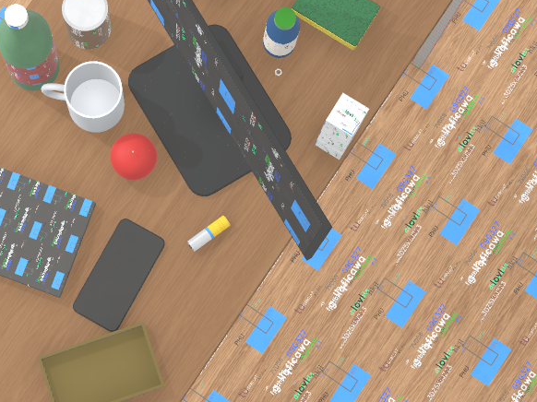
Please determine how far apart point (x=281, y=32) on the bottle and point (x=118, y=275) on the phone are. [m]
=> 0.42 meters
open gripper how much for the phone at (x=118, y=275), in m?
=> 0.07 meters
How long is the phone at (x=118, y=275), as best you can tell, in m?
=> 0.15 meters
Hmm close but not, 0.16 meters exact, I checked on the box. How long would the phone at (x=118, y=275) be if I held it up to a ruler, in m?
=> 0.16 meters
